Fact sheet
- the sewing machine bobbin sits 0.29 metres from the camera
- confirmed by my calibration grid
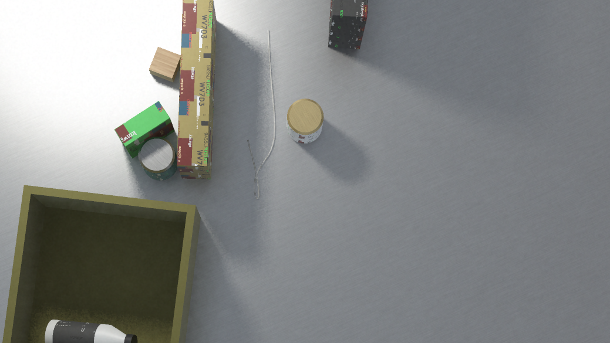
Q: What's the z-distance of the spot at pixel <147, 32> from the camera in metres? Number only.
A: 3.58
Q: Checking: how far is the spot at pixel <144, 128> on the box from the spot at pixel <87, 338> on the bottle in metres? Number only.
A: 0.39
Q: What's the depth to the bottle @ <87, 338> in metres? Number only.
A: 3.39
